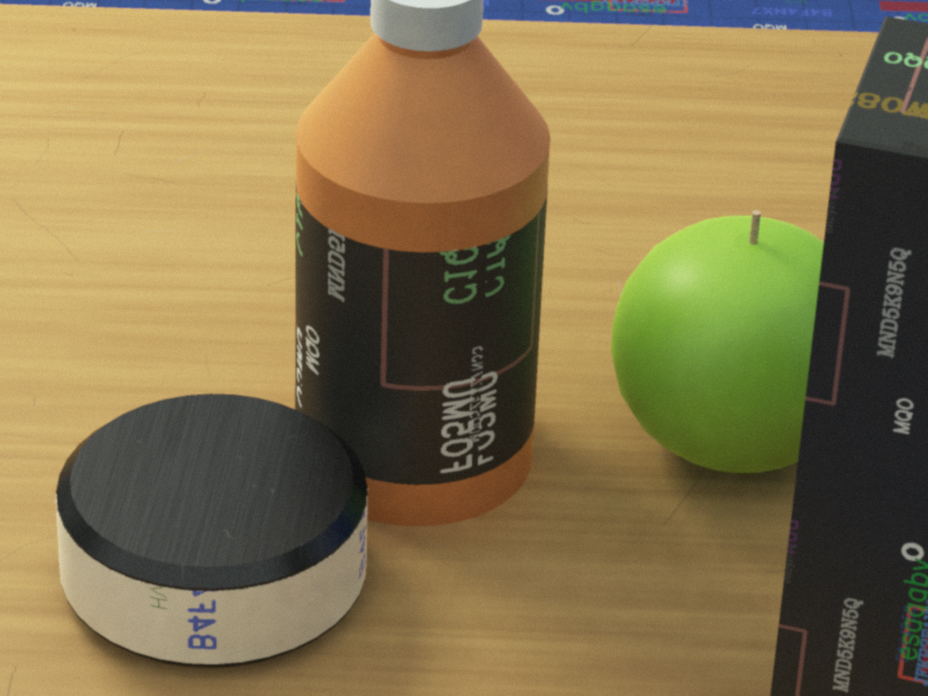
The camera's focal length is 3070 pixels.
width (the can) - 8.3 centimeters
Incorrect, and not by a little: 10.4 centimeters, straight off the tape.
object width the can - 10.4 centimeters
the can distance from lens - 102.5 centimeters
